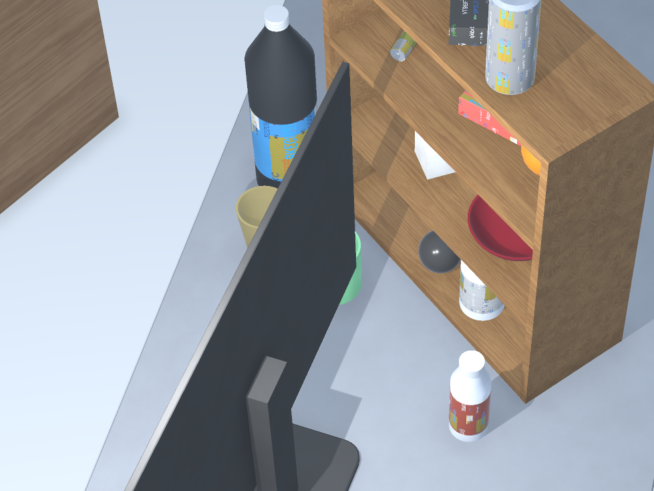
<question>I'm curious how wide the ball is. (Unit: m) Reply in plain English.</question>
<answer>The width across the ball works out to 0.05 m.</answer>
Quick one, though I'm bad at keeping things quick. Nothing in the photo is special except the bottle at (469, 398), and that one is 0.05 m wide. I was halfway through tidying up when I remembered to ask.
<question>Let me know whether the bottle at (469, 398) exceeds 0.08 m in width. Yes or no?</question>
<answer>No.</answer>
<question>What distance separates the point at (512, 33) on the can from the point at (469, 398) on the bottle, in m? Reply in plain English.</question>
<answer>The straight-line distance between the point at (512, 33) on the can and the point at (469, 398) on the bottle is 0.52 m.</answer>
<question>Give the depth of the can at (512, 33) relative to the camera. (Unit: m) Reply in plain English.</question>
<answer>The distance between the lens and the can at (512, 33) is 1.98 m.</answer>
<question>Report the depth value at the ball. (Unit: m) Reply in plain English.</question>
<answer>The ball sits 2.46 m from the camera.</answer>
